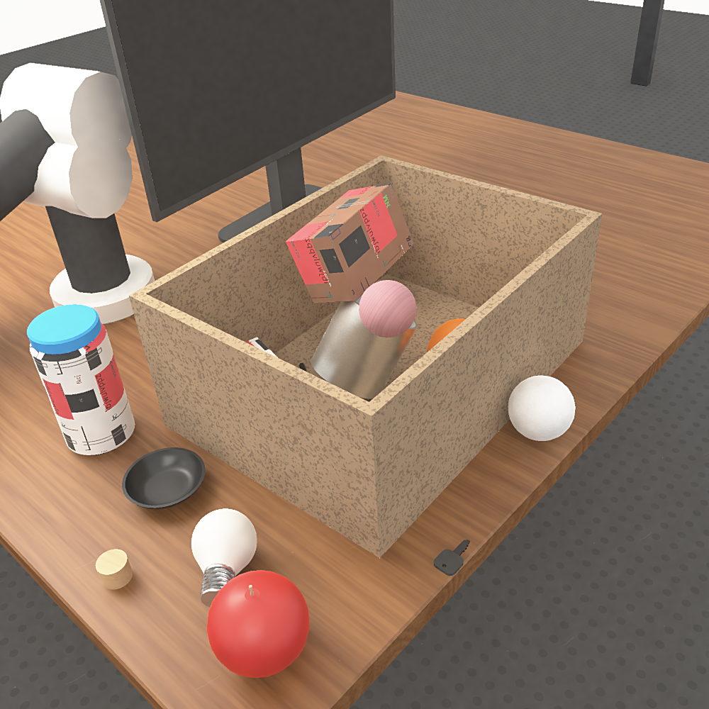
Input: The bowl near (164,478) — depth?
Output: Depth: 77 cm.
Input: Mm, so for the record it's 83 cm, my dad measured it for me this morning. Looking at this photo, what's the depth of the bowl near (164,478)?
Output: Using the given value, 83 cm.
